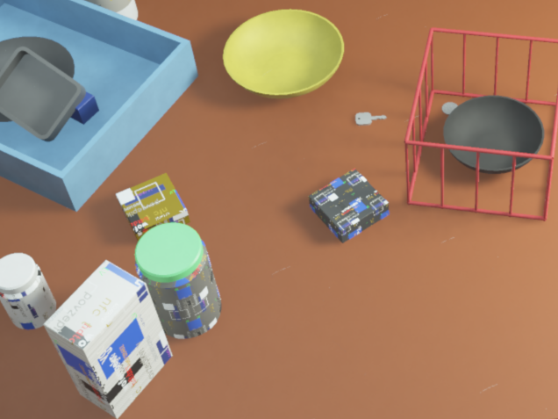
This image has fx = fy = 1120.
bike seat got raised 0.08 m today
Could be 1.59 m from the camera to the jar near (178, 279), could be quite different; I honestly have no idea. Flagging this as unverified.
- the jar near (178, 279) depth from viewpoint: 1.35 m.
